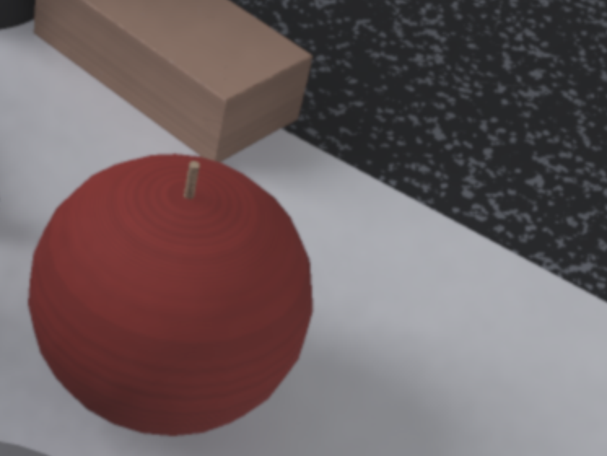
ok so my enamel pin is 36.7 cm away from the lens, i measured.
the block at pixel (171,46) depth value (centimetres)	47.3
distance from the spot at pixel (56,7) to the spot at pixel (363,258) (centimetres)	14.3
